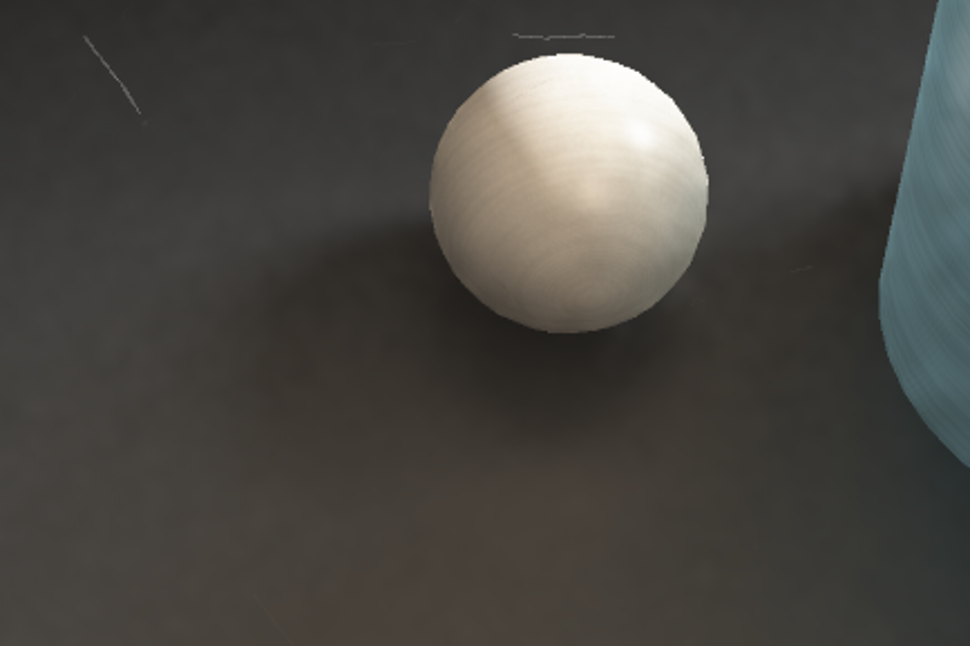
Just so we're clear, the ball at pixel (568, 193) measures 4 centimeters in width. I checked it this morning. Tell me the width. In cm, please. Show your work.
True size ≈ 4.0 cm (given)
So the width is 4.0 cm.
